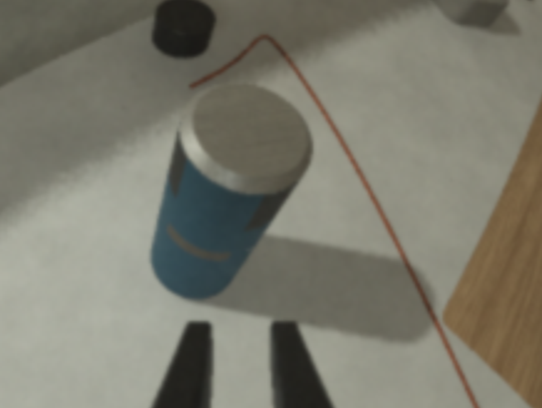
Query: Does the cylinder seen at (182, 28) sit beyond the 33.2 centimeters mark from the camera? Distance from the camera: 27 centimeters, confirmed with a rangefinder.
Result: Nope
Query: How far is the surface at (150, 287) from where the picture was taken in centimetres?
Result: 21.7 centimeters
